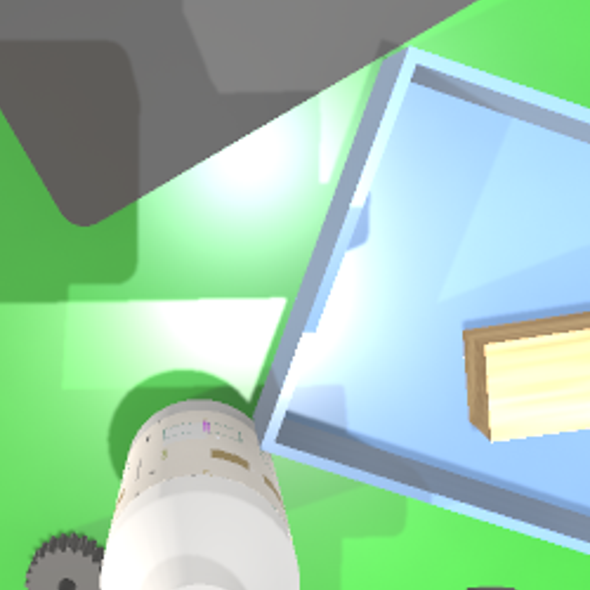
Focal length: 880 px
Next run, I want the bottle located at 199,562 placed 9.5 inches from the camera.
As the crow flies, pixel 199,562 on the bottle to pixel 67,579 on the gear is 5.5 inches.
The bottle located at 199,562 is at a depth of 8.3 inches.
